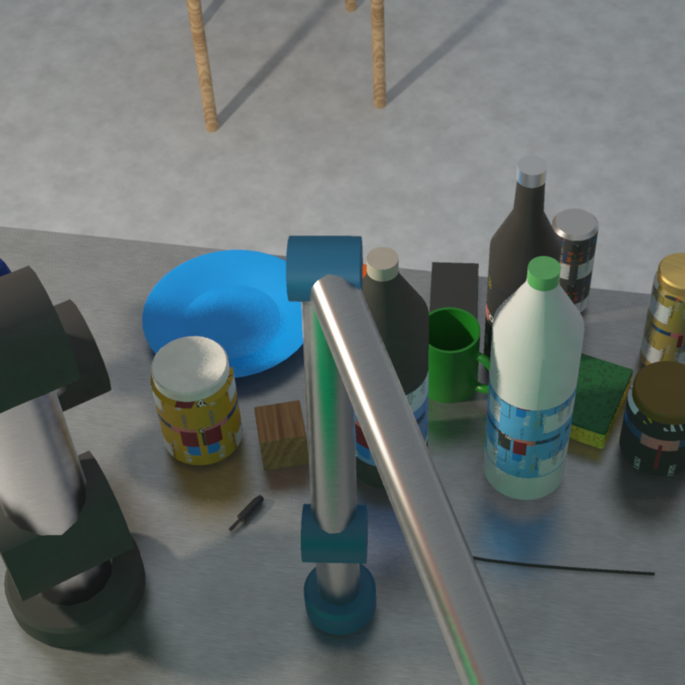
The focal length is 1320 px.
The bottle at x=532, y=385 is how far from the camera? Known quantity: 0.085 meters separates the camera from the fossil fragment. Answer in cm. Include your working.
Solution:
Real size ≈ 8.6 cm
Edges: (489, 375), (576, 380)
Size in the image = √((576 - 489)² + (380 - 375)²) = 87 px
Distance = focal length × real size / size in the image = 1320 × 8.6 / 87 = 130.5 cm
